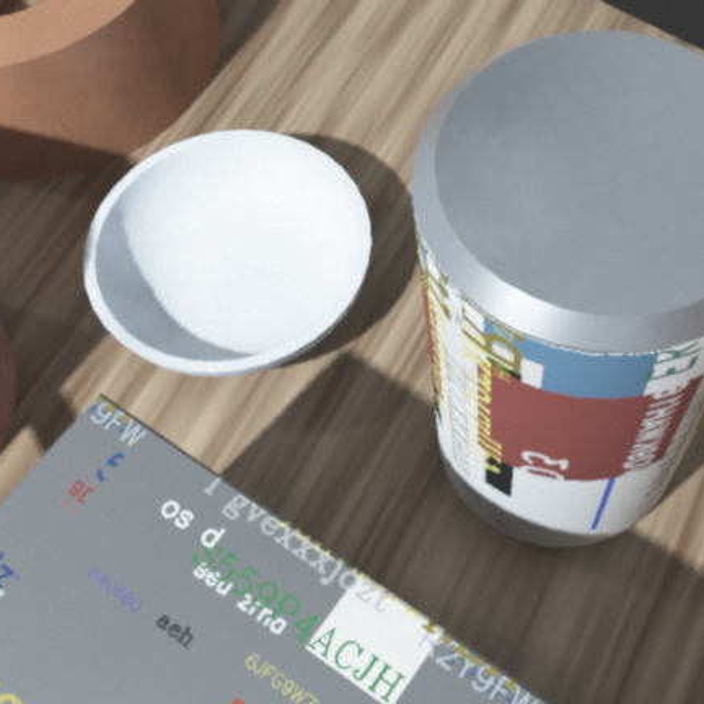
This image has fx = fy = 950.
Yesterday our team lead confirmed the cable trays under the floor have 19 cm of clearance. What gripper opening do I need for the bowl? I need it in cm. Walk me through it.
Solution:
Depth ≈ 26.6 cm
Edge pixels: (85, 253), (369, 253)
Size in the image = 369 - 85 = 284 px
Physical size = depth * size in the image / focal length = 26.6 * 284 / 950 = 8.0 cm
